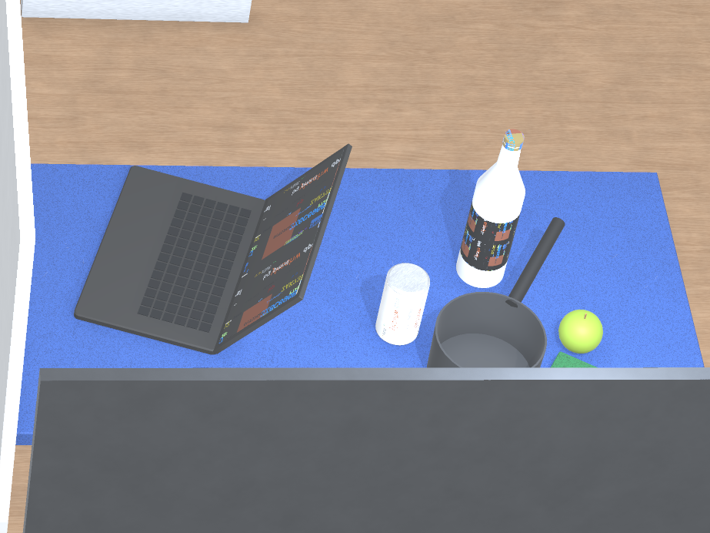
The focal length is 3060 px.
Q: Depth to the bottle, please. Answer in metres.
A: 4.65 meters
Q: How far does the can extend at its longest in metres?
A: 0.13 meters
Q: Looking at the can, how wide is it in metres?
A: 0.06 meters
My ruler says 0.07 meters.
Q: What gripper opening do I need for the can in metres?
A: 0.07 meters
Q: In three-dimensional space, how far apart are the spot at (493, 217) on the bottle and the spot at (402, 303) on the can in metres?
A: 0.22 meters
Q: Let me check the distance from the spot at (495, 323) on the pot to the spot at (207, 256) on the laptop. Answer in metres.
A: 0.49 meters
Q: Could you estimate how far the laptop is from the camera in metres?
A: 5.08 meters
